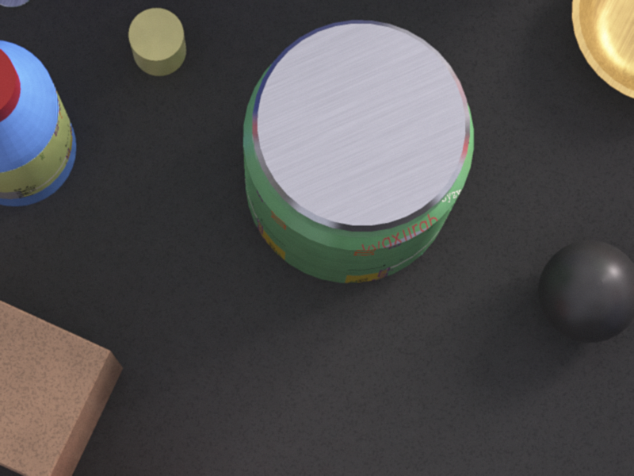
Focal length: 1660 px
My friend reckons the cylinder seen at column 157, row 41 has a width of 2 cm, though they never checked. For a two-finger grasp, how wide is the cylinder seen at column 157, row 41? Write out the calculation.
Depth: about 70.8 cm
Opposite edges: (131, 46), (184, 37)
Size in pixels = sqrt((184 - 131)^2 + (46 - 37)^2) = 54 px
Physical size = depth * size in pixels / focal length = 70.8 * 54 / 1660 = 2.3 cm
